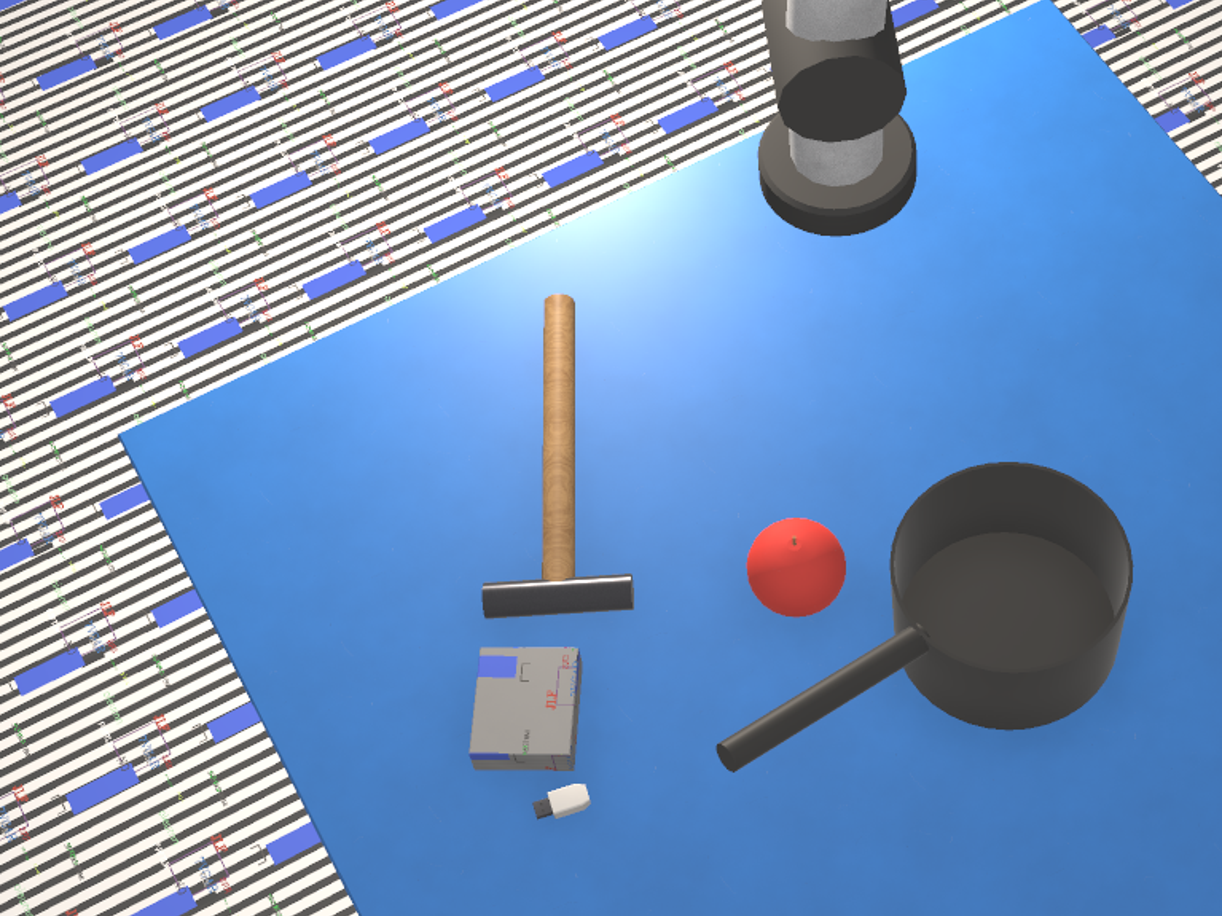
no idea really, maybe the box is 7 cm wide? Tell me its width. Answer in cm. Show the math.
Distance ~ 172.8 cm
Opposite edges: (476, 705), (577, 712)
Span in pixels = sqrt((577 - 476)**2 + (712 - 705)**2) = 101 px
Focal length ~ 2420 px
Actual span = distance * span in pixels / focal length = 172.8 * 101 / 2420 = 7.2 cm
